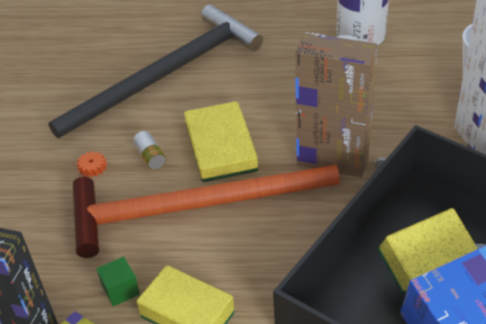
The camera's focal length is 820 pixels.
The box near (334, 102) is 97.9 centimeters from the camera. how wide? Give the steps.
Distance ≈ 97.9 cm (given)
Endpoints: (295, 101), (371, 107)
Size in pixels = √((371 - 295)² + (107 - 101)²) = 76 px
Actual size = distance × size in pixels / focal length = 97.9 × 76 / 820 = 9.1 cm
